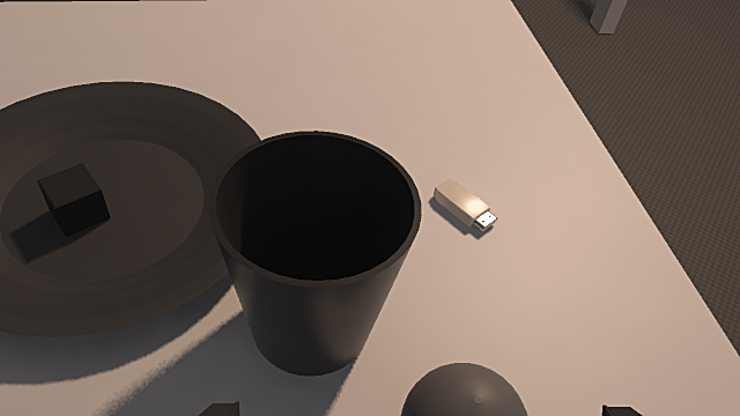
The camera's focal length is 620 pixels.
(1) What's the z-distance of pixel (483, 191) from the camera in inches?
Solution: About 16.5 inches.
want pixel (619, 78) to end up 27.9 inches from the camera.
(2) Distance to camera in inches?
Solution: Its depth is about 67.4 inches.
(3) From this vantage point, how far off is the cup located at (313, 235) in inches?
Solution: Roughly 13.1 inches from the viewpoint.
